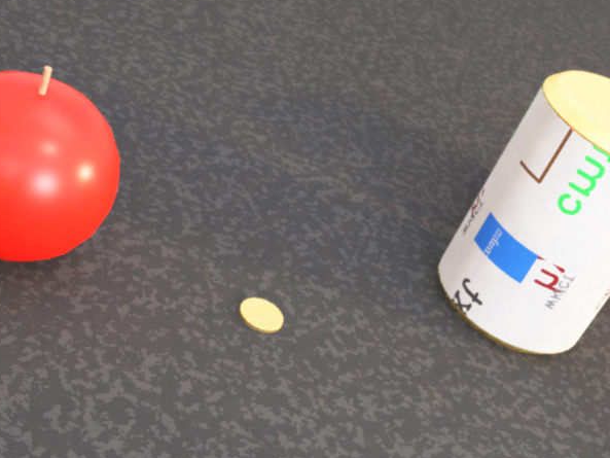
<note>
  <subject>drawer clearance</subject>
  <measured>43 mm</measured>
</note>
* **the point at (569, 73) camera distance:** 461 mm.
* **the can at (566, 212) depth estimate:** 436 mm.
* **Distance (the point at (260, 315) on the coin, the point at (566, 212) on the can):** 132 mm.
